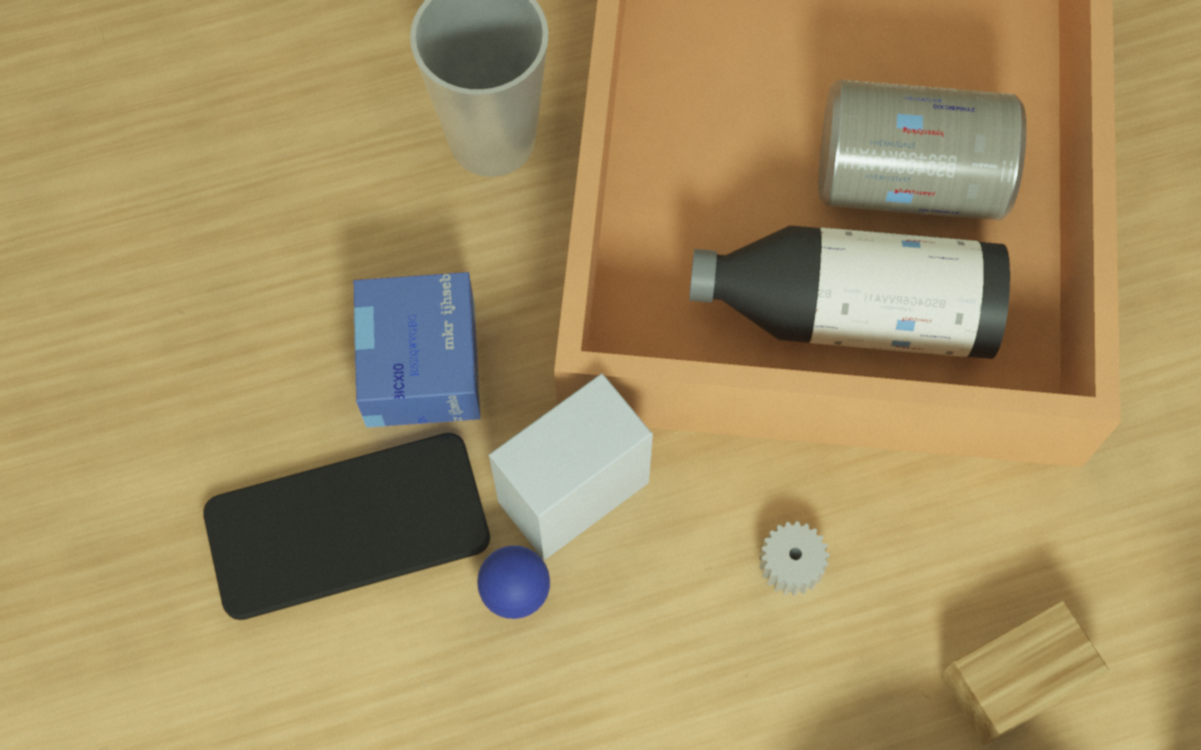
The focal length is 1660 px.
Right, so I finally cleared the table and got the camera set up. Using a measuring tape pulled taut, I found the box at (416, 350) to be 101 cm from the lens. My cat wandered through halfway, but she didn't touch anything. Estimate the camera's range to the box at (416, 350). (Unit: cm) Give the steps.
Distance: about 101.0 cm, as given
Answer: 101.0 cm
